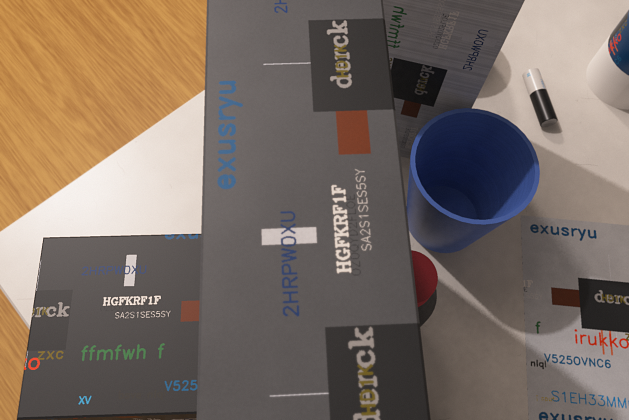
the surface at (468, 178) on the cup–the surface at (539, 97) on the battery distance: 10.6 centimeters
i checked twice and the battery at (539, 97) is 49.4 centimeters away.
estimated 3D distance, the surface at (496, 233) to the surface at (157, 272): 30.4 centimeters
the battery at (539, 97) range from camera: 49.4 centimeters
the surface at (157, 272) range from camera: 23.7 centimeters
